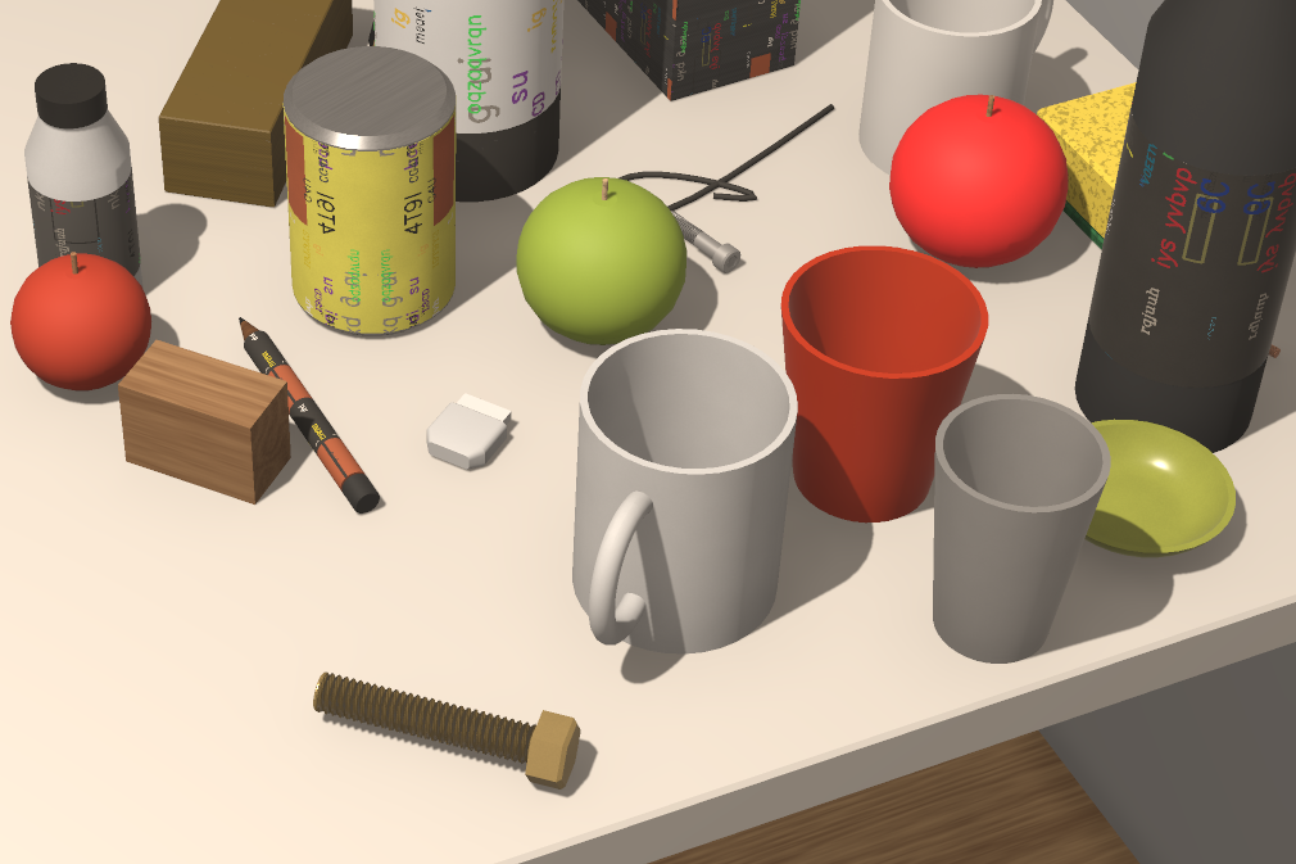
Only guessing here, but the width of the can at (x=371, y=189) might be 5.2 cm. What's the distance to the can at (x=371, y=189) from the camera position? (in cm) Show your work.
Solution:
True size ≈ 7.2 cm
Opposite edges: (288, 191), (454, 191)
Size in pixels = 454 - 288 = 166 px
Focal length ≈ 2730 px
Depth = focal length · true size / size in pixels = 2730 · 7.2 / 166 = 118.4 cm
